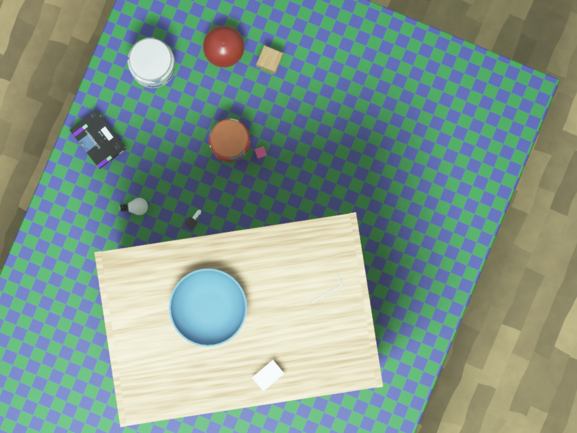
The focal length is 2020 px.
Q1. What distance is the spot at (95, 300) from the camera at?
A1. 12.7 feet

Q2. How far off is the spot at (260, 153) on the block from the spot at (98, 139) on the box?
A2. 1 foot

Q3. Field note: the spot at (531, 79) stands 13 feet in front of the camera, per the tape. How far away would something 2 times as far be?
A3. 26 feet

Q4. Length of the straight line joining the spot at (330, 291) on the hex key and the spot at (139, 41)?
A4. 2.5 feet

